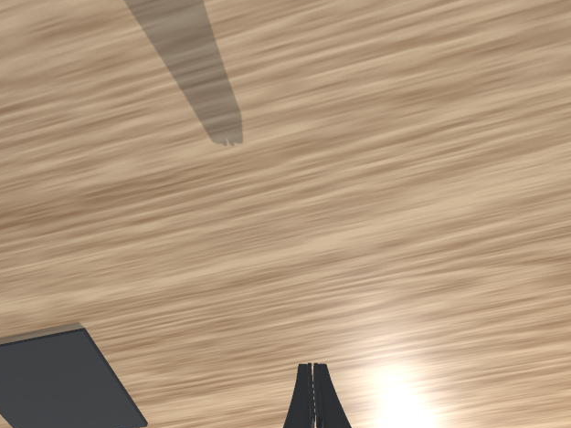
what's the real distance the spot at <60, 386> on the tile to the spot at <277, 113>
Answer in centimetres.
18.2
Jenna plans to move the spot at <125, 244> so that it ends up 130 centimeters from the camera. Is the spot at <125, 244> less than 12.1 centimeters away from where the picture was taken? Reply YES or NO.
NO
